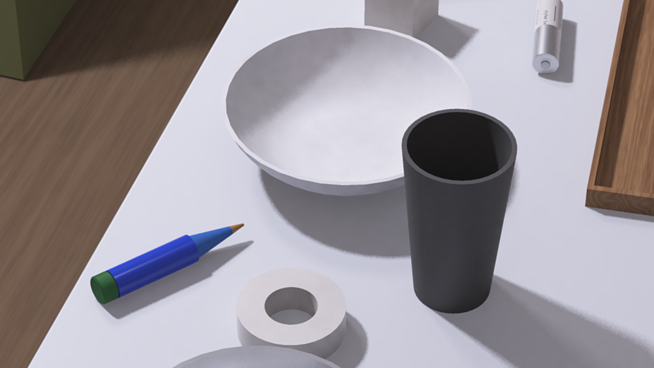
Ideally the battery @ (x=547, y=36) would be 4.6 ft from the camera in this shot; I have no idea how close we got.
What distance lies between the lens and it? around 5.2 ft
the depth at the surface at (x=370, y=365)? around 4.6 ft
